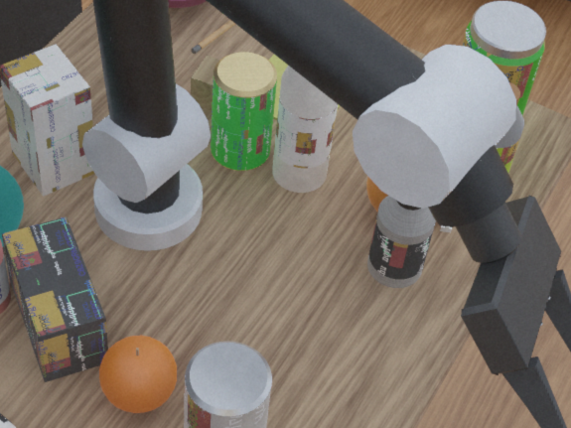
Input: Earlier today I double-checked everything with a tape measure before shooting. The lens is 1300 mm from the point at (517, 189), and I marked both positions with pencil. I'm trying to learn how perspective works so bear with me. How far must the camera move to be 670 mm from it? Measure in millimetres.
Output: 630 mm
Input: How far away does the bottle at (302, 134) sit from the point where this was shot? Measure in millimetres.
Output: Around 1204 mm
